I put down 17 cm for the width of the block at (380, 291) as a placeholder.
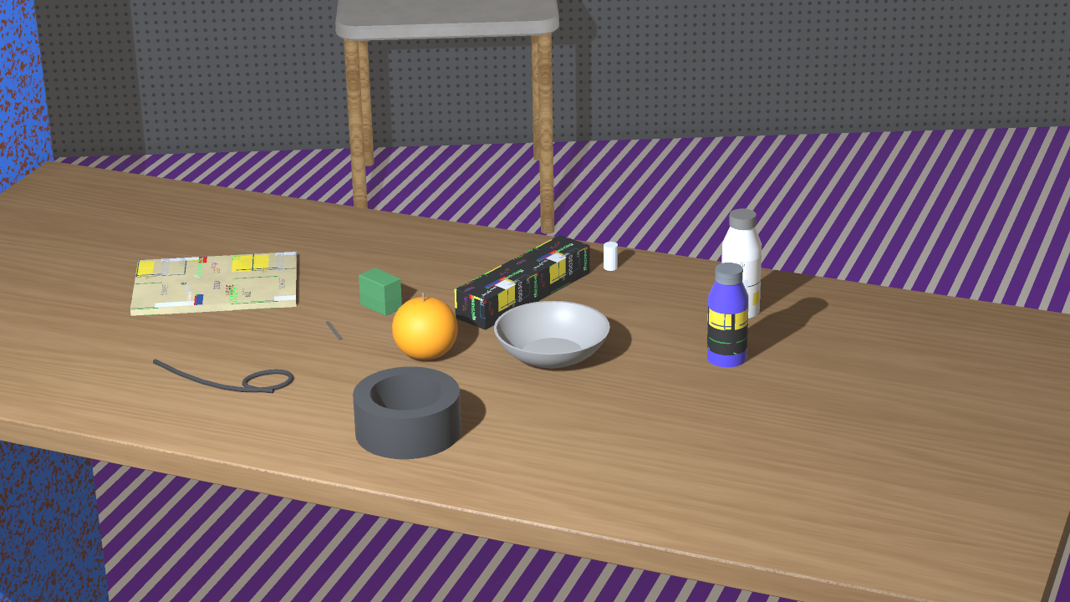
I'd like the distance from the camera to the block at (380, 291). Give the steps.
Actual size ≈ 5.0 cm
Opposite edges: (359, 293), (400, 290)
Size in the image = √((400 − 359)² + (293 − 290)²) = 41 px
Focal length ≈ 2200 px
Distance from the camera = focal length × actual size ÷ size in the image = 2200 × 5.0 ÷ 41 = 268.3 cm
